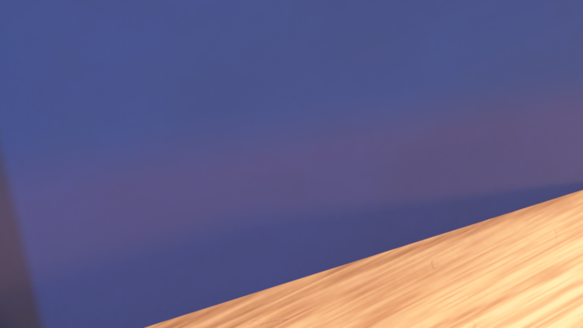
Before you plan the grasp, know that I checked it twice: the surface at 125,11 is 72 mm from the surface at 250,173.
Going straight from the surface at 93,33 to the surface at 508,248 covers 175 mm.
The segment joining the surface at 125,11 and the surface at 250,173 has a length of 72 mm.
